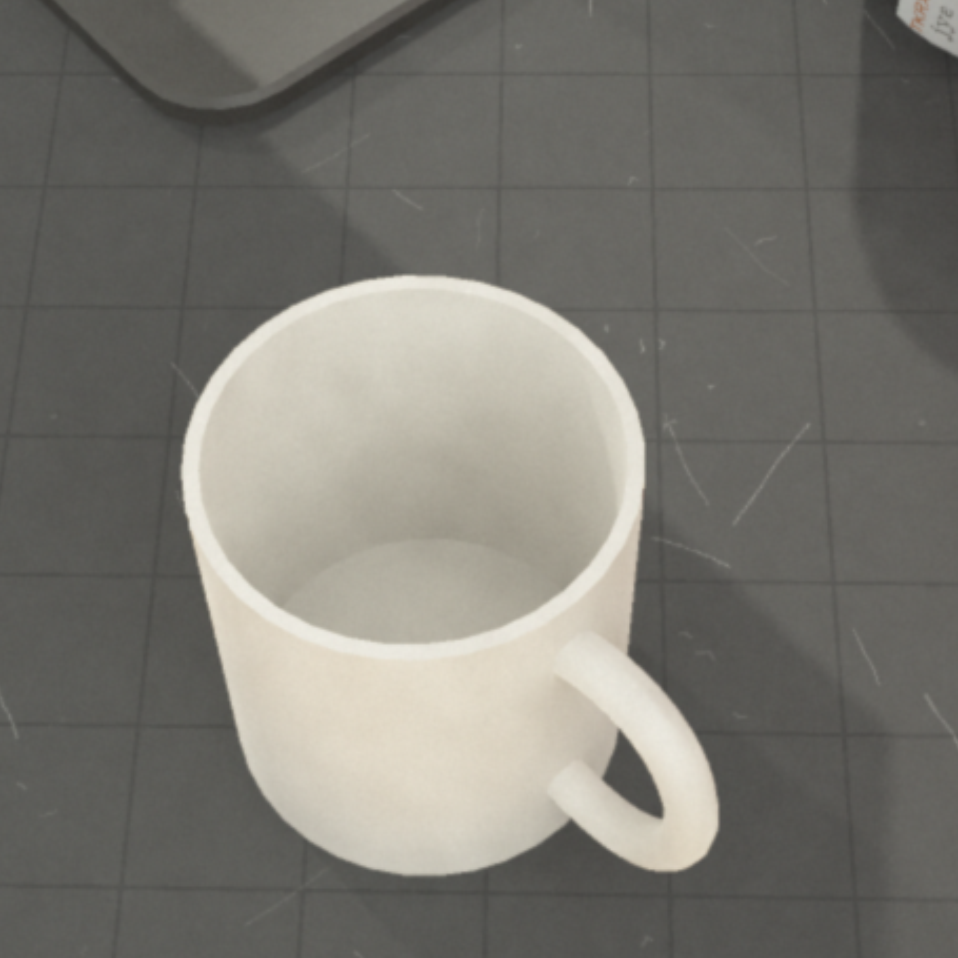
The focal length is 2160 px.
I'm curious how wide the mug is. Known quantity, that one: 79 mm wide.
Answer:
79 mm.
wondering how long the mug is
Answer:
121 mm.
